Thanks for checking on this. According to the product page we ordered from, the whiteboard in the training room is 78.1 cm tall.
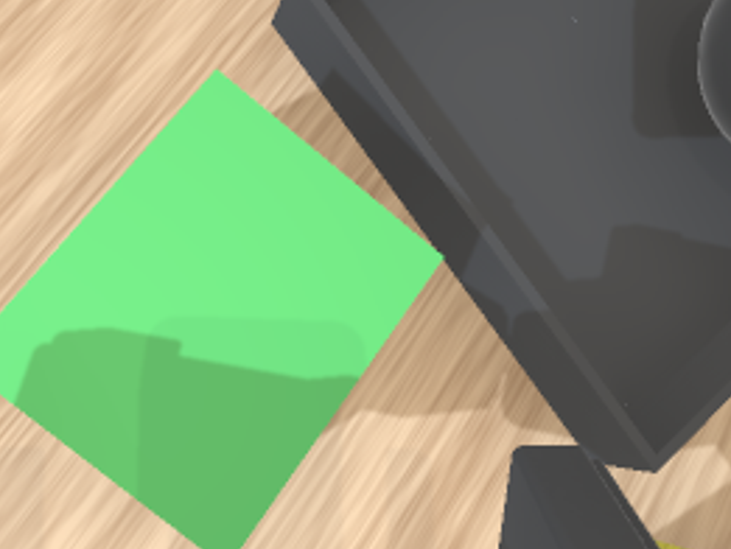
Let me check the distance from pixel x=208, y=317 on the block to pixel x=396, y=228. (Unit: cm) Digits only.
3.8
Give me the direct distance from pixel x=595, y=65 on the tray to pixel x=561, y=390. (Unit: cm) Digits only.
9.3
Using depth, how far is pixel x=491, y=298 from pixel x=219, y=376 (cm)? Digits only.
8.7
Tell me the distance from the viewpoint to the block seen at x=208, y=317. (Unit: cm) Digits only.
11.9
